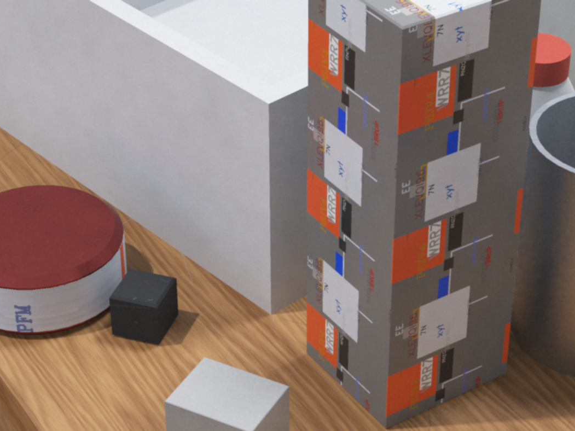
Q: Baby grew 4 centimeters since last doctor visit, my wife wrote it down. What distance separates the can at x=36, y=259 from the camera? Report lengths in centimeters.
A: The scene depth at the can at x=36, y=259 is 78.3 centimeters.
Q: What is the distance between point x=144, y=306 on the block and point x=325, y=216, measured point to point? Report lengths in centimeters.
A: In the real scene, point x=144, y=306 on the block and point x=325, y=216 are separated by 10.8 centimeters, point to point.
